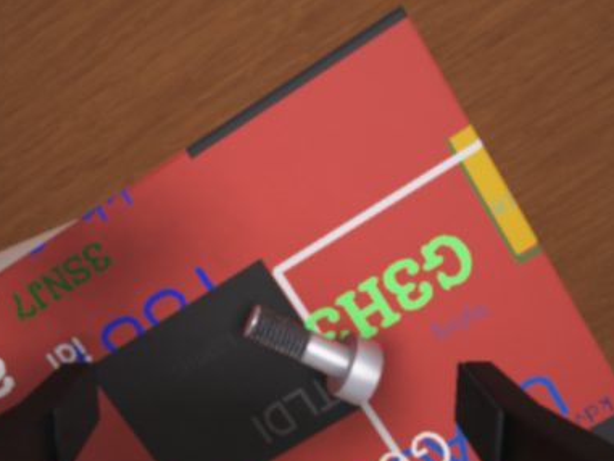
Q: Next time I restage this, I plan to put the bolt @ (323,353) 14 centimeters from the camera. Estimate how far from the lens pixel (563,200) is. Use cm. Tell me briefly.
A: Measured from the camera, pixel (563,200) is 92.7 cm away.
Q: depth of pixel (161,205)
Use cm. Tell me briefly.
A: The distance between the lens and pixel (161,205) is 15.7 cm.
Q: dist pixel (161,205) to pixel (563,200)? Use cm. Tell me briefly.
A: Measured point to point, pixel (161,205) and pixel (563,200) are 95.1 cm apart.
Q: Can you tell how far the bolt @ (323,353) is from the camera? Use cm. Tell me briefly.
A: The depth of the bolt @ (323,353) is 15.6 cm.
